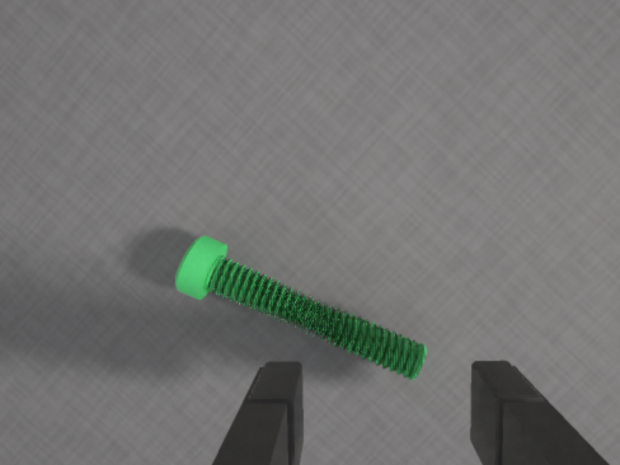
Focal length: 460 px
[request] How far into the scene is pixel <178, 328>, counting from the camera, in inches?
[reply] 6.1
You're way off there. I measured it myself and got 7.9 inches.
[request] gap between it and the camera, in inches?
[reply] 7.9
